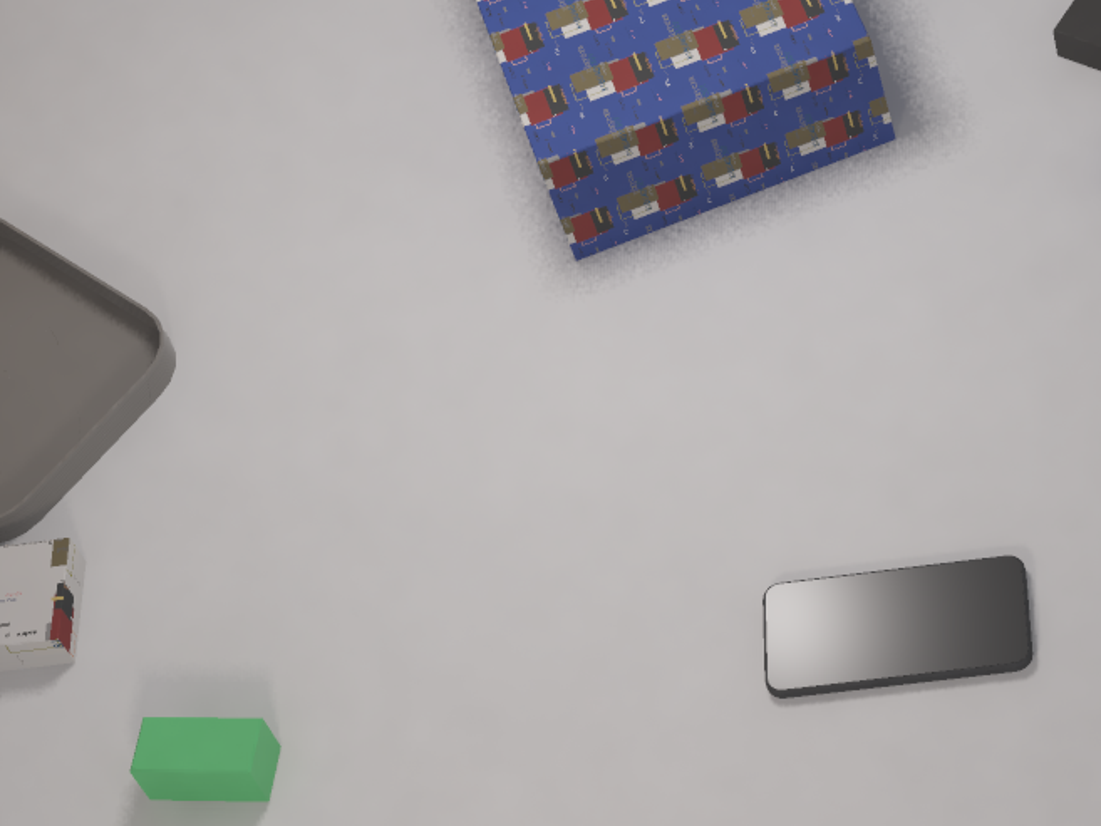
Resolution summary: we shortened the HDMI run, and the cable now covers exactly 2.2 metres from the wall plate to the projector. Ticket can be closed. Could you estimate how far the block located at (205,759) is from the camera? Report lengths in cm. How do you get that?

Physical span: about 4.7 cm
Endpoints: (204, 799), (205, 717)
Span in the image = sqrt((205 - 204)^2 + (799 - 717)^2) = 82 px
Focal length: about 3340 px
Depth = focal length * physical span / span in the image = 3340 * 4.7 / 82 = 191.4 cm
